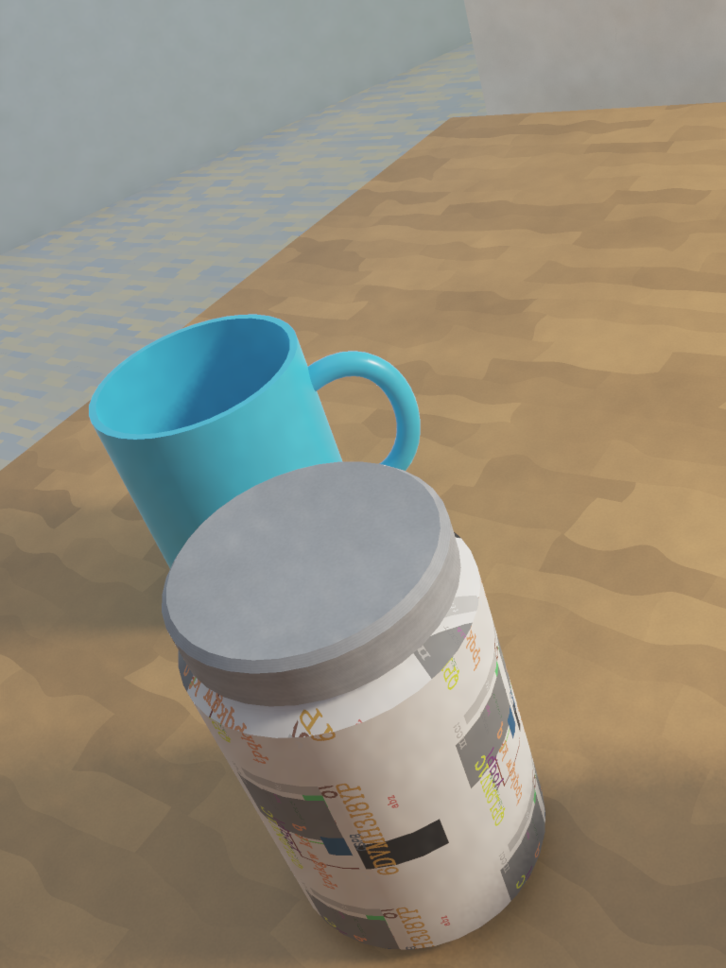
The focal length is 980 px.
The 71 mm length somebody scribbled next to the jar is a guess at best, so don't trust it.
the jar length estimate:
134 mm.
